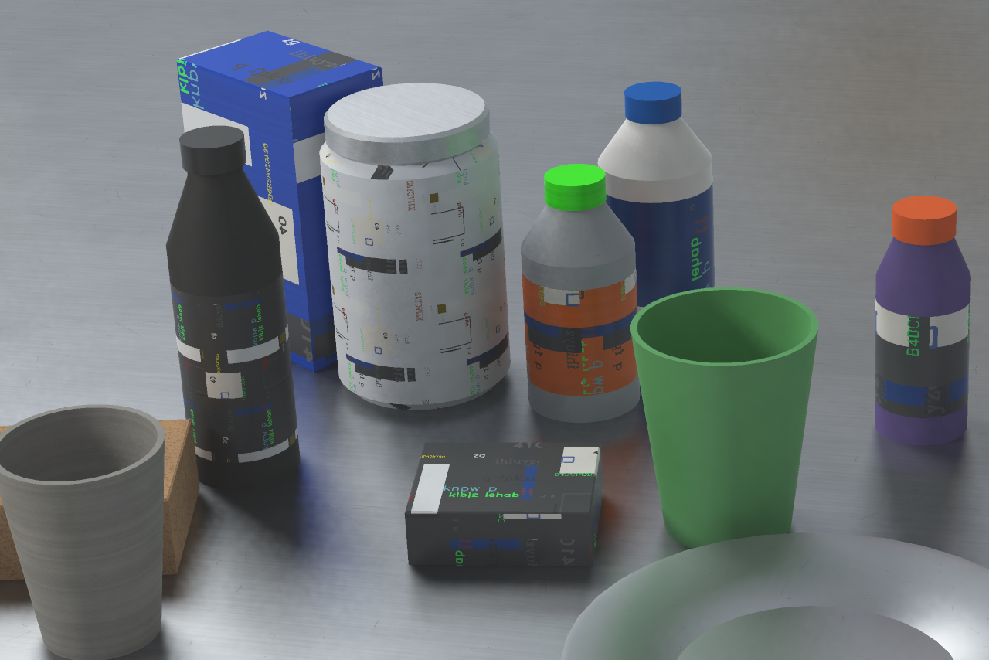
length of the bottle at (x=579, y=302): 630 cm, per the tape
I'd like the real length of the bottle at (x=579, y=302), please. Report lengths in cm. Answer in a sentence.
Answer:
That 630 cm doesn't fit this picture. I'd estimate 12.9 cm.
